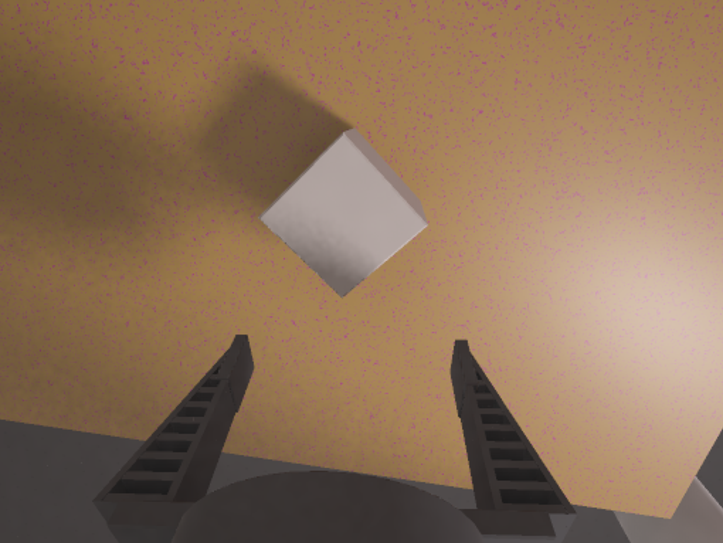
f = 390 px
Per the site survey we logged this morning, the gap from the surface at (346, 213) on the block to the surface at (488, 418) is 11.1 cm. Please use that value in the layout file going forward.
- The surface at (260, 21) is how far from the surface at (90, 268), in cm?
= 20.7
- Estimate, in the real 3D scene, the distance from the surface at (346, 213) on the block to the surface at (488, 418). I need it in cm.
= 11.1
